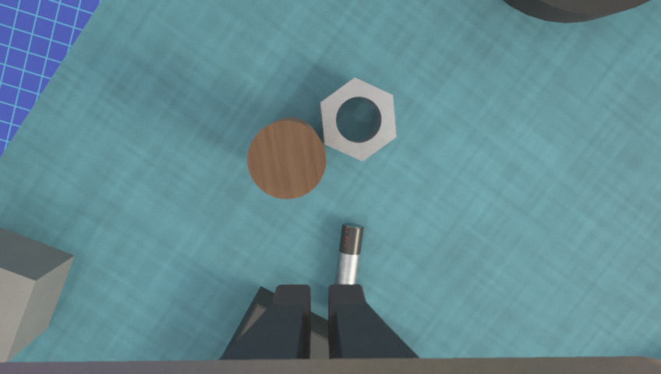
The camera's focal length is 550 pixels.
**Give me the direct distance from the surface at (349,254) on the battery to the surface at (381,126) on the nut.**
0.062 meters

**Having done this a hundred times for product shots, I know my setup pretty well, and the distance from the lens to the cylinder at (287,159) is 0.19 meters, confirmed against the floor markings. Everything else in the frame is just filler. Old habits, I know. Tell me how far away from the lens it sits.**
0.19 meters

